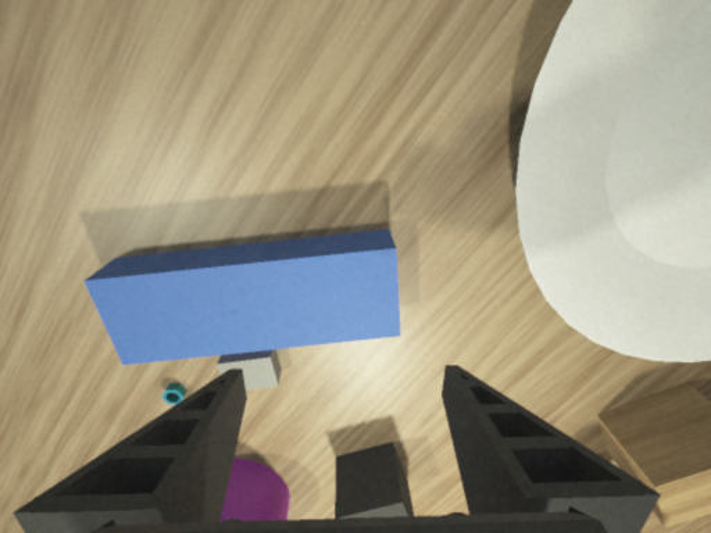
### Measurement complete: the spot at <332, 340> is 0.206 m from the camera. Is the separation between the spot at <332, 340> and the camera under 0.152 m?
Nope.

